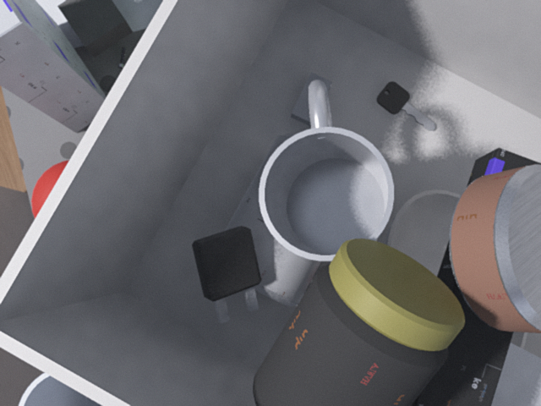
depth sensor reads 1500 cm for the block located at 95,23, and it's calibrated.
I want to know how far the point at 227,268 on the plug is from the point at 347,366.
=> 13.1 cm
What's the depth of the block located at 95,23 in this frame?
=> About 45.1 cm, going by the photo. Is 1500 cm a typo?
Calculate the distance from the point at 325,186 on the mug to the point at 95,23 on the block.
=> 23.4 cm
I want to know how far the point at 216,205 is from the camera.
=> 45.8 cm
